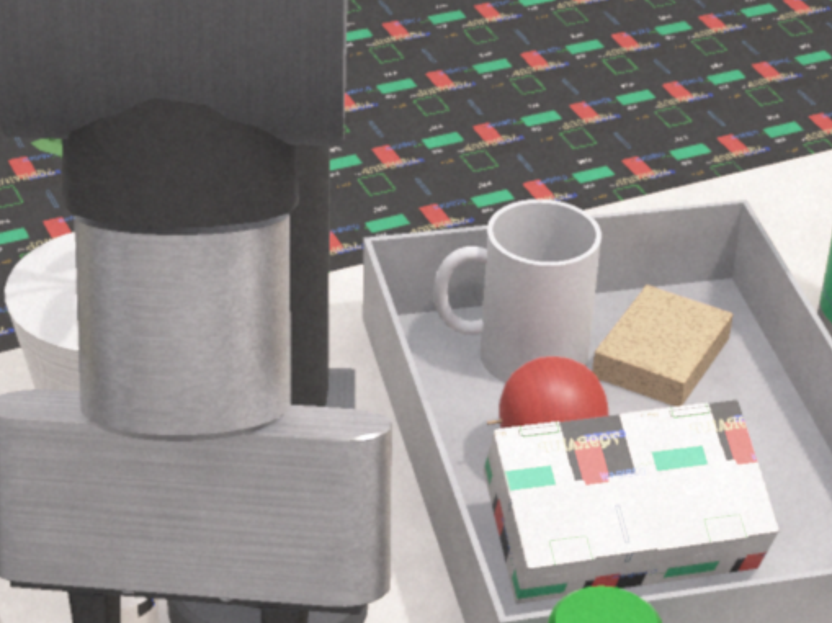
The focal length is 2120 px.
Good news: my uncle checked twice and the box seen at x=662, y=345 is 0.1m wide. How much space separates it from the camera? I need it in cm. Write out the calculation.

Physical span = 10.0 cm, as given
Endpoints: (613, 328), (711, 362)
Apparent span = √((711 - 613)² + (362 - 328)²) = 104 px
Distance from the camera = focal length · physical span / apparent span = 2120 · 10.0 / 104 = 203.8 cm
